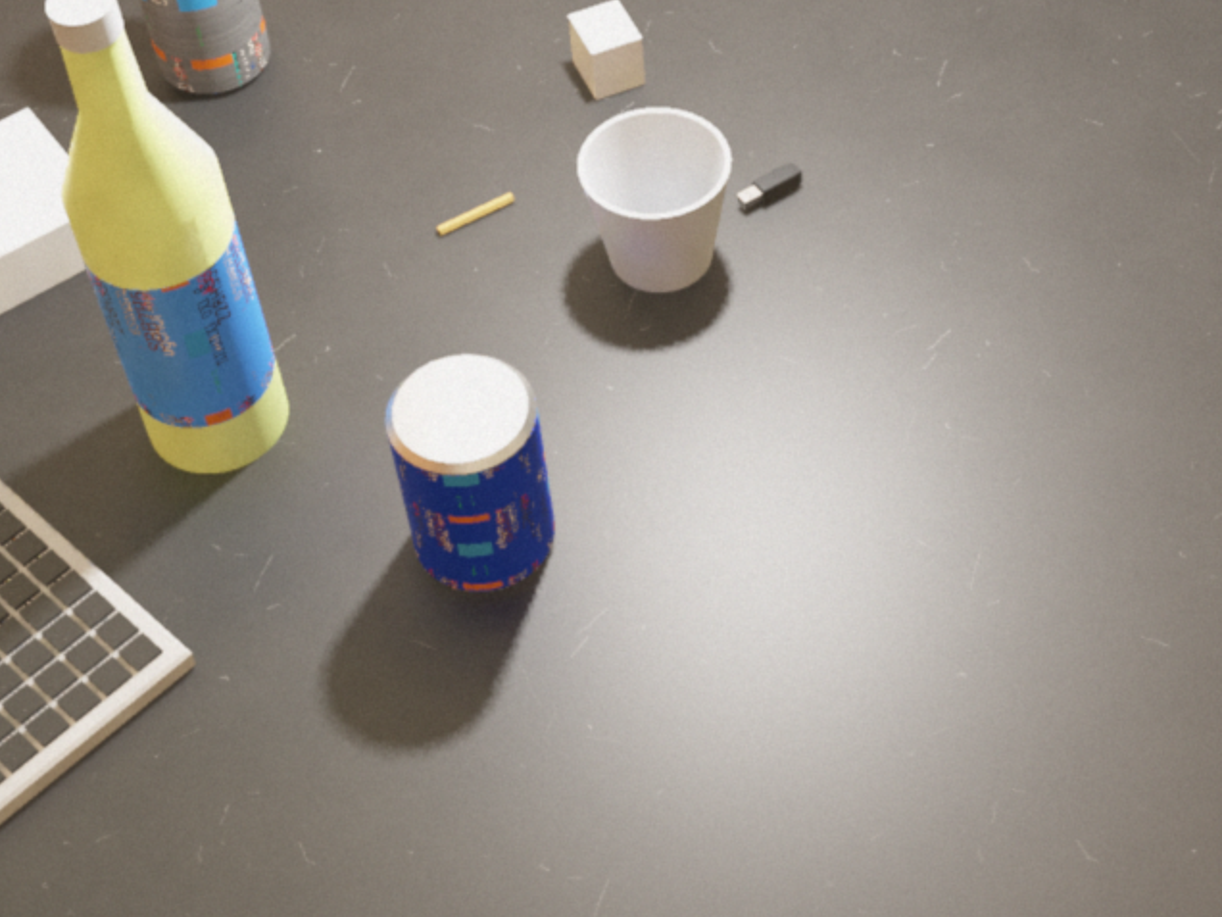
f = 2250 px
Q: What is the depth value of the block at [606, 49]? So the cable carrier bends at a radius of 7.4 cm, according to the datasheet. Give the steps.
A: Real size: about 4.5 cm
Endpoints: (573, 60), (640, 38)
Apparent size = sqrt((640 - 573)^2 + (60 - 38)^2) = 71 px
Distance = focal length * real size / apparent size = 2250 * 4.5 / 71 = 142.6 cm
